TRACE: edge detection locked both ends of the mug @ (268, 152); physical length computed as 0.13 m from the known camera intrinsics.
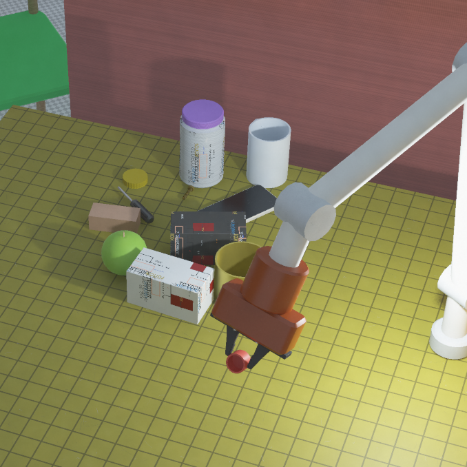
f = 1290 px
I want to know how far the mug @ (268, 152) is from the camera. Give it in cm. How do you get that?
Actual span = 13.0 cm (your figure)
Opposite edges: (266, 187), (270, 117)
Span in pixels = √((270 - 266)² + (187 - 117)²) = 70 px
Depth = focal length × actual span / span in pixels = 1290 × 13.0 / 70 = 239.6 cm
